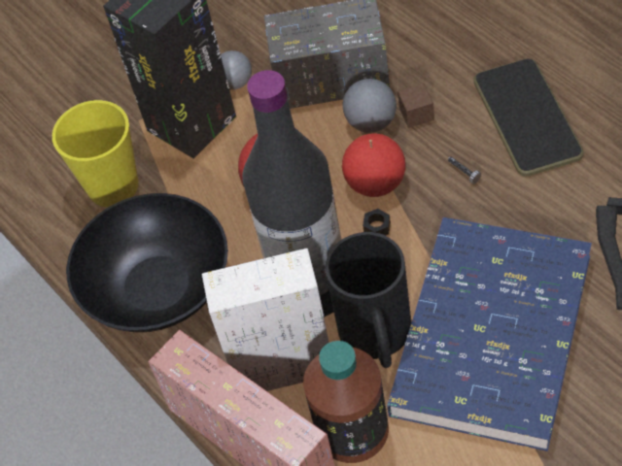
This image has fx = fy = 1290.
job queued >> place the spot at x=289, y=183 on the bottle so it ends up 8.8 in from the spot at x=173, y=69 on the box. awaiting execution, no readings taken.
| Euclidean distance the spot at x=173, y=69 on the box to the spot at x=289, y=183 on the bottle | 10 in |
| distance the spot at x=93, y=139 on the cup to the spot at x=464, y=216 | 15.6 in |
